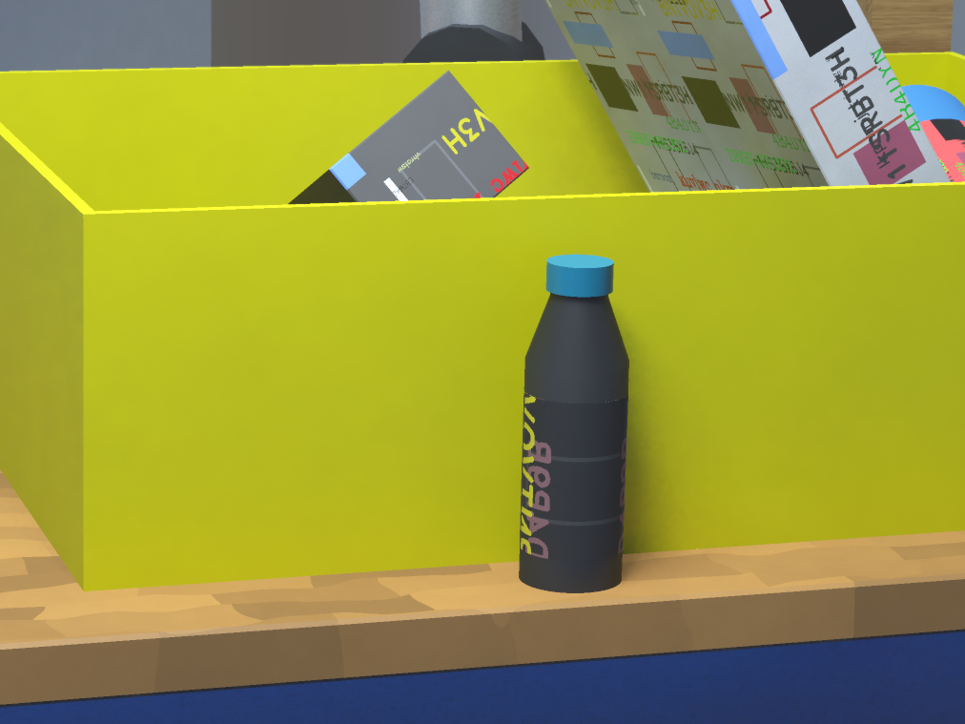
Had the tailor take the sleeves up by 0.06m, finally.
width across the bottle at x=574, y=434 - 0.05m
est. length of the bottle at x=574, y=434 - 0.15m
